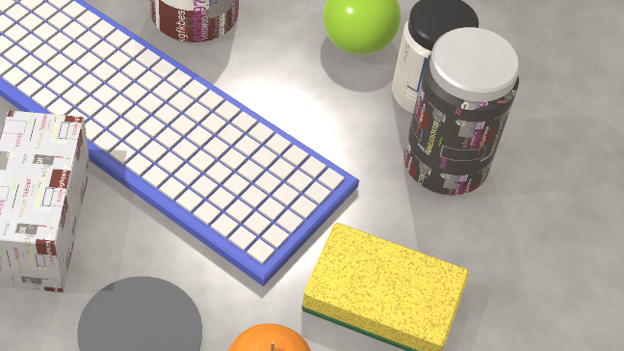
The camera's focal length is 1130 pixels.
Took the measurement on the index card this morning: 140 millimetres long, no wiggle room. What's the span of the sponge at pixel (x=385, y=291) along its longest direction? about 112 millimetres
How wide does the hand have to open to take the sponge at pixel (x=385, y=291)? about 77 millimetres
